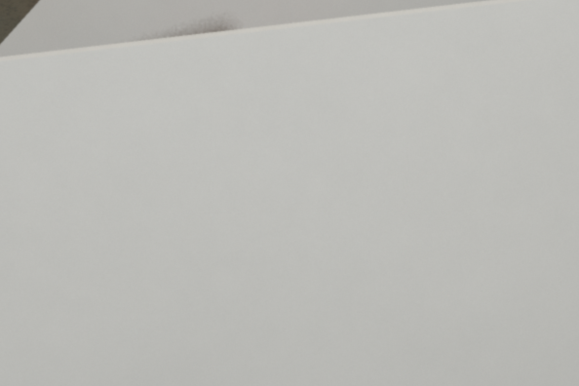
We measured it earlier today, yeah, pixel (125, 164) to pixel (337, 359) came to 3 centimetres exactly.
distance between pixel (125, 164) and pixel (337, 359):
3 centimetres
